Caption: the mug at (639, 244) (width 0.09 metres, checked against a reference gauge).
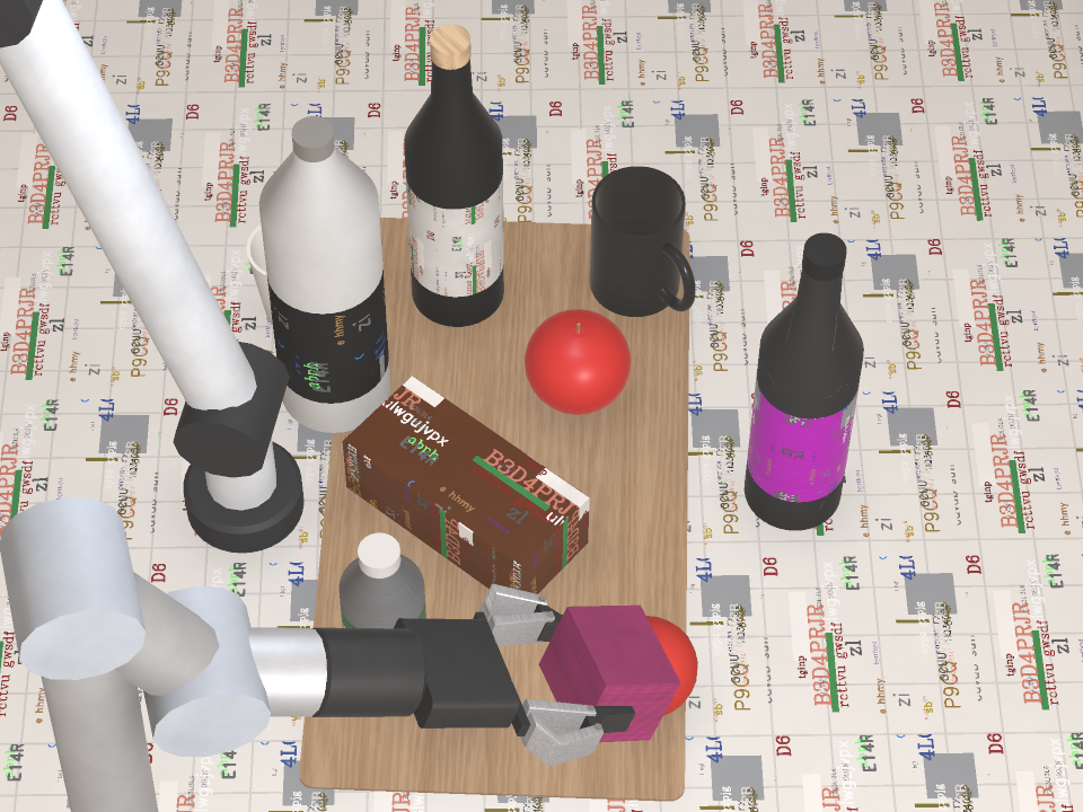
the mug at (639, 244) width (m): 0.09
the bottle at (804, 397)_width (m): 0.09
